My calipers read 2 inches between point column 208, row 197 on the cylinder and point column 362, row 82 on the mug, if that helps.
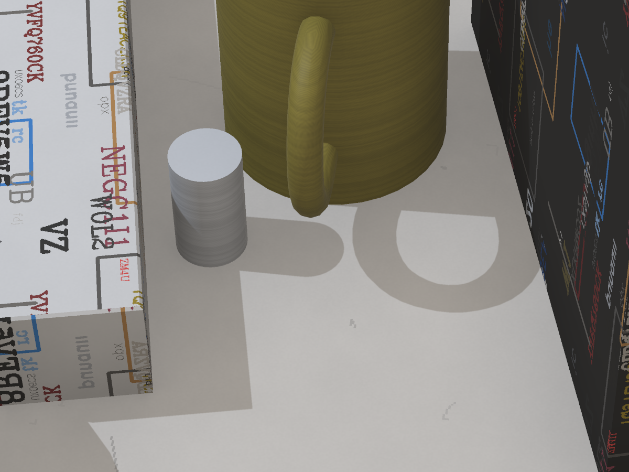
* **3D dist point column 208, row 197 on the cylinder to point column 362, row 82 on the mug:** 2 inches.
